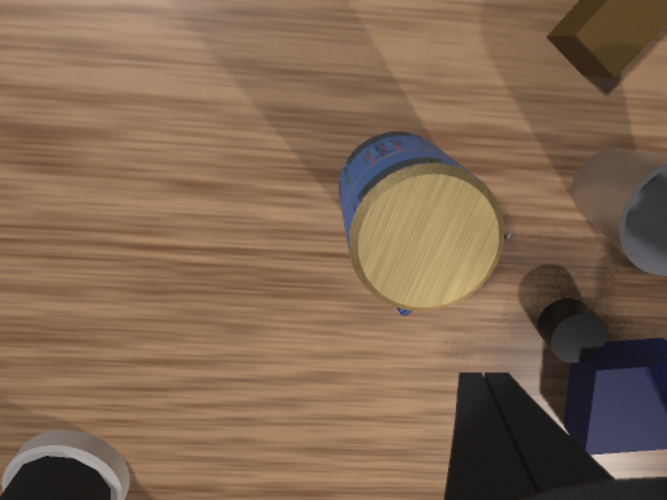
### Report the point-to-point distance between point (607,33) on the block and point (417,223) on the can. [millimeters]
Around 156 millimetres

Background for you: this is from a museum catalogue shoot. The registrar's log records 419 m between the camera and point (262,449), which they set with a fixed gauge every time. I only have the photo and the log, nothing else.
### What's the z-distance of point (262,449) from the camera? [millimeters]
About 419 millimetres, going by the photo. Is 419 m a typo?

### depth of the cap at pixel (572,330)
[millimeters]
Around 364 millimetres

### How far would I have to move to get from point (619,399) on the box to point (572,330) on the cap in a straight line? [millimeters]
Around 63 millimetres

